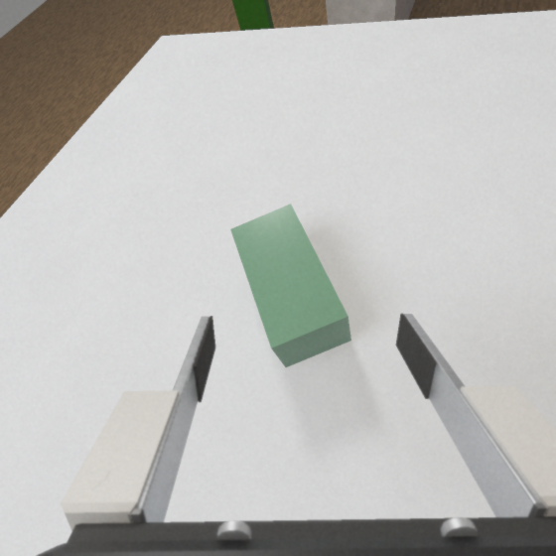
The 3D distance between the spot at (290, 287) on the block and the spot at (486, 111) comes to 21.7 centimeters.
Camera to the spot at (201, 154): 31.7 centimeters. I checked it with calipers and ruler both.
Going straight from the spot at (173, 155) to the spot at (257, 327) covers 20.4 centimeters.
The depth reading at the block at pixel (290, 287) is 18.3 centimeters.
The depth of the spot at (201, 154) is 31.7 centimeters.
